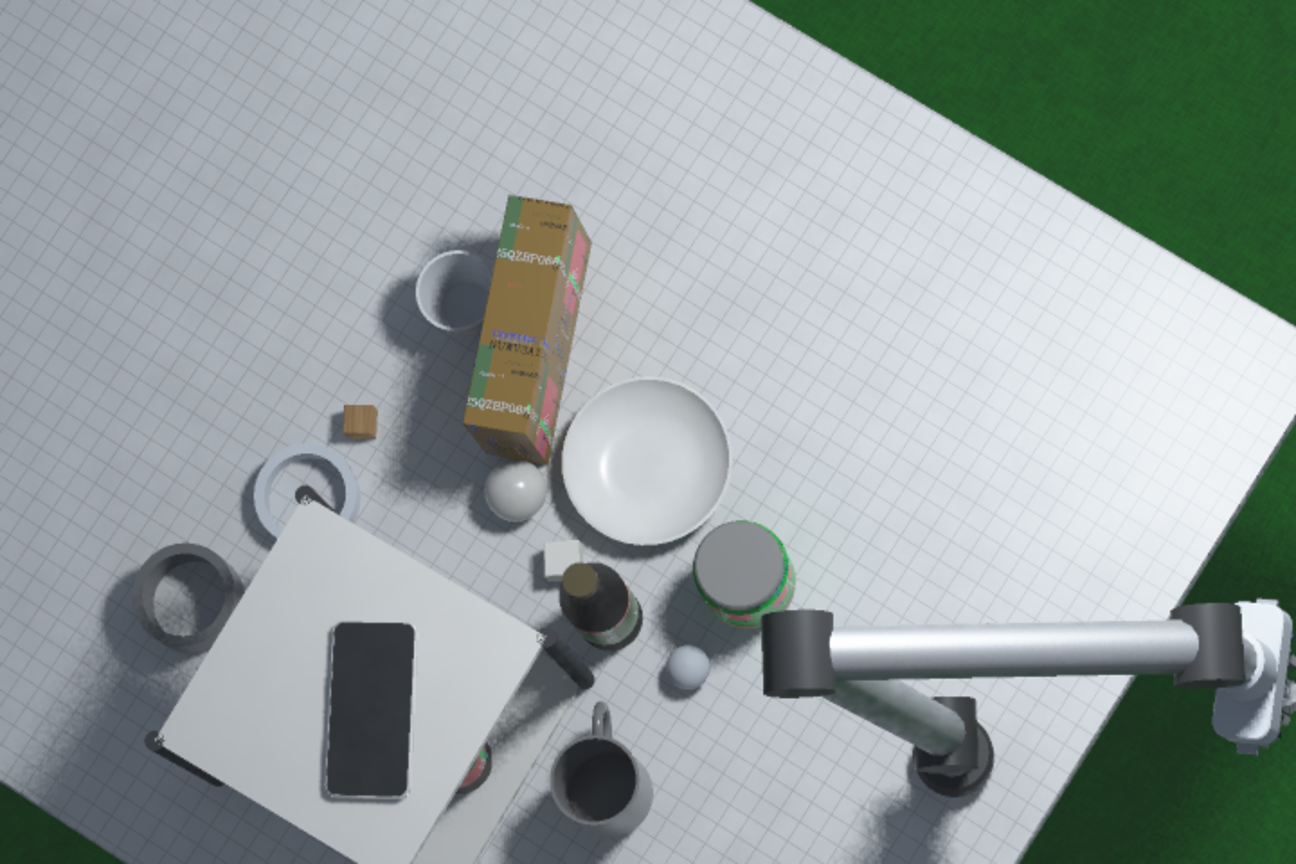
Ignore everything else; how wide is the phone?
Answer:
0.07 metres
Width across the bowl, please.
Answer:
0.15 metres
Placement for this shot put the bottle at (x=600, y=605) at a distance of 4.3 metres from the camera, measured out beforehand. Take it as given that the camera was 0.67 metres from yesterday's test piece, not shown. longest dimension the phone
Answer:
0.16 metres
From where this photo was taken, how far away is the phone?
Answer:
4.18 metres
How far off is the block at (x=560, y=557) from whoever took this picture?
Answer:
4.46 metres
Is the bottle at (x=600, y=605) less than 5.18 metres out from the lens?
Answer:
yes
